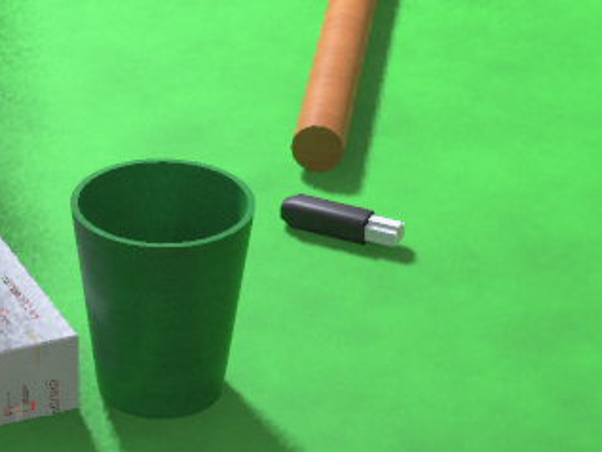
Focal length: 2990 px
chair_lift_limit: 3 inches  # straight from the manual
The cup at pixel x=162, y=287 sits 46.5 inches from the camera.
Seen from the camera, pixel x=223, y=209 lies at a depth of 48.3 inches.
